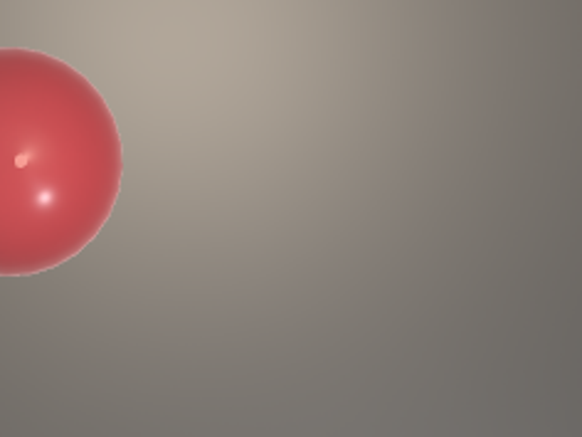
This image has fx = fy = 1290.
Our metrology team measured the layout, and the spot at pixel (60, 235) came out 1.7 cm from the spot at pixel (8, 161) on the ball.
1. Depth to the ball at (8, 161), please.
20.9 cm
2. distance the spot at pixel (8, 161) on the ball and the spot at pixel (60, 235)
1.7 cm
